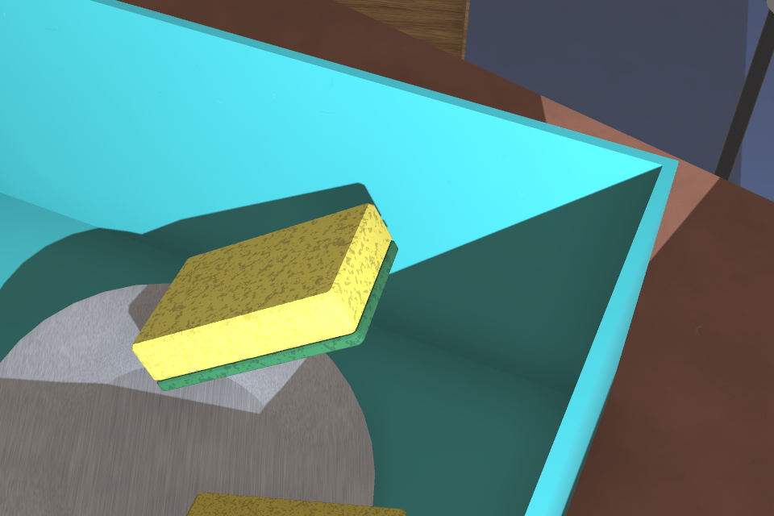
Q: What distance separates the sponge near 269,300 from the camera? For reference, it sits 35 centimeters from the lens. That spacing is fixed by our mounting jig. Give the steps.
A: Distance from the camera ~ 35.0 cm (as stated)
No estimate is needed, so the answer is 35.0 cm.
